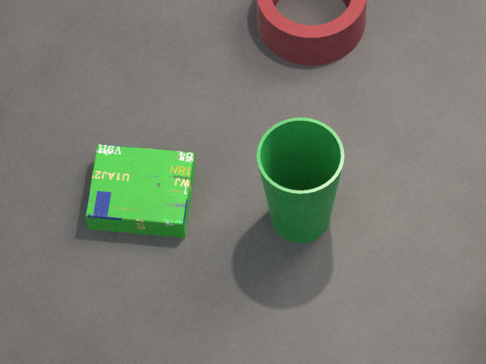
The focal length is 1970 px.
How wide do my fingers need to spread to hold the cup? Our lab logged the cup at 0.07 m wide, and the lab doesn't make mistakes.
0.07 m
